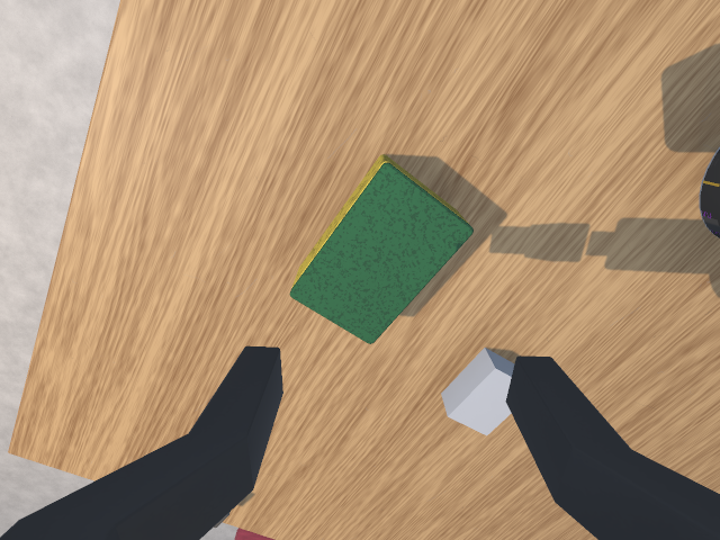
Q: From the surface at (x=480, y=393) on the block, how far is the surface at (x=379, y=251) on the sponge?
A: 5.2 inches
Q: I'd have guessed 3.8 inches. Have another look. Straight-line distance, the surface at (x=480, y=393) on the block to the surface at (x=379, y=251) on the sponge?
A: 5.2 inches
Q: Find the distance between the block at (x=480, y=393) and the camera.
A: 9.6 inches
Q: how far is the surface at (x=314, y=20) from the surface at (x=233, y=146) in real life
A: 2.9 inches
